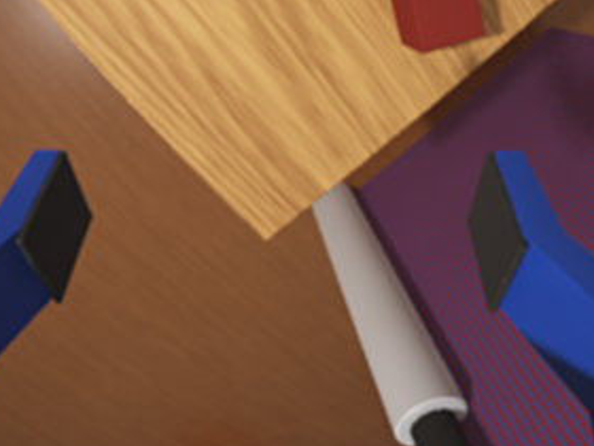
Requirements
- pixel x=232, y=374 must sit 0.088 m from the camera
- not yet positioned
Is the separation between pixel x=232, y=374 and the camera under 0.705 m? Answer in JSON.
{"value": false}
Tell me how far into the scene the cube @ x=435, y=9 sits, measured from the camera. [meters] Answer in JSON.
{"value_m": 0.314}
